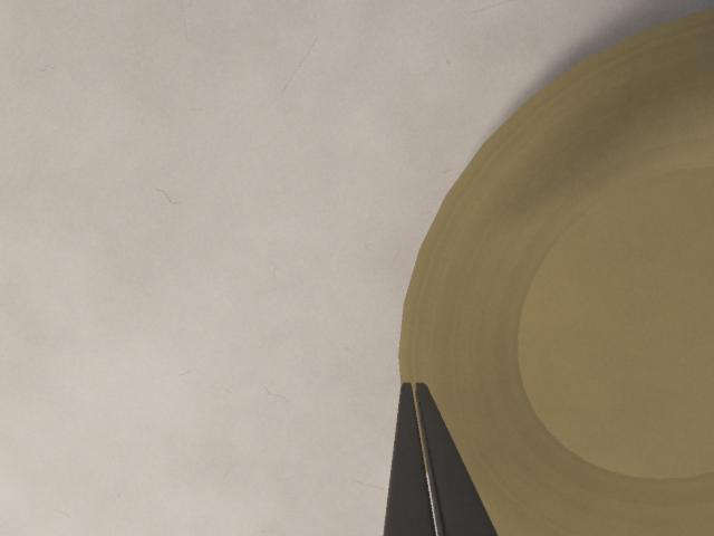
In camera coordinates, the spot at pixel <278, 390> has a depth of 7.1 inches.
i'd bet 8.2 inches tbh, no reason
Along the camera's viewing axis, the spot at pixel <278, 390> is 7.1 inches out.
